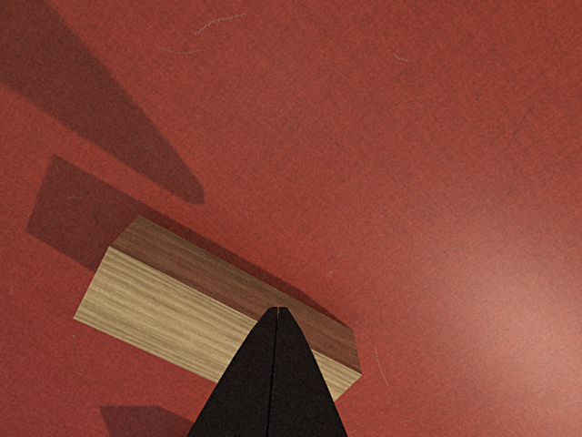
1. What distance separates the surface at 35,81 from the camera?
14.5 cm.
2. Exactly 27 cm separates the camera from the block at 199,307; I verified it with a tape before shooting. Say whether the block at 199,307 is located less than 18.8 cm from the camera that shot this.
No.
